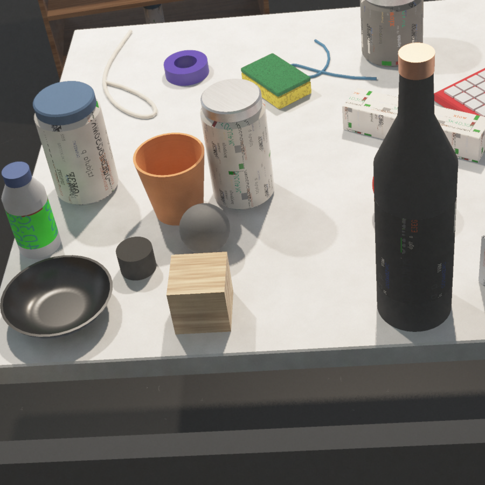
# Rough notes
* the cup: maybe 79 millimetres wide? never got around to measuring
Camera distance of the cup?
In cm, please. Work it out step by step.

Physical size ≈ 7.3 cm
Edges: (145, 190), (203, 164)
Apparent size = √((203 − 145)² + (190 − 164)²) = 64 px
Focal length ≈ 1000 px
Depth = focal length × physical size / apparent size = 1000 × 7.3 / 64 = 114.1 cm
